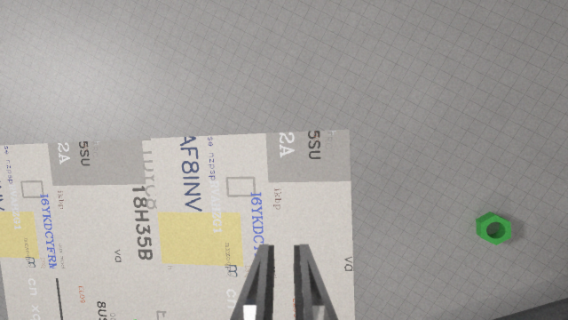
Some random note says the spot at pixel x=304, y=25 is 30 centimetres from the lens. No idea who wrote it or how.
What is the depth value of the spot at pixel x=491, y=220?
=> roughly 19.7 centimetres
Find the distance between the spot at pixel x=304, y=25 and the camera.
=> roughly 21.4 centimetres
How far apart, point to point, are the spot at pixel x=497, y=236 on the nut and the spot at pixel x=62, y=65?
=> roughly 32.3 centimetres
